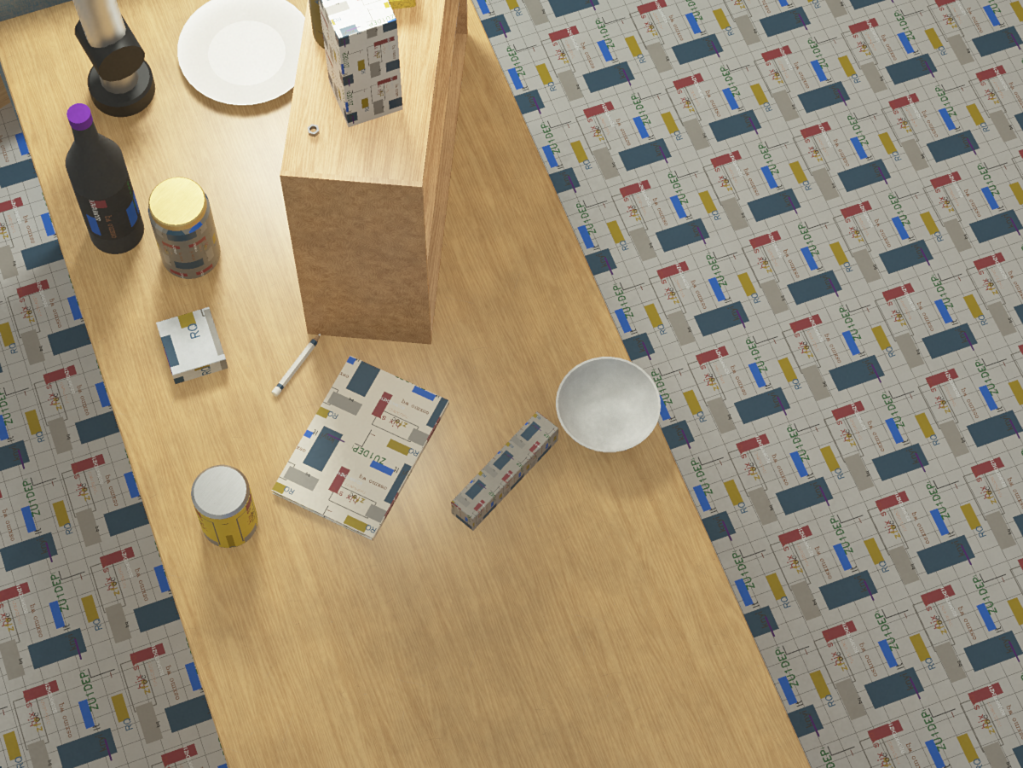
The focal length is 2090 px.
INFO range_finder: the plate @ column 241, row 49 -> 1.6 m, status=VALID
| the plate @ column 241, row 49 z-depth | 1.6 m. |
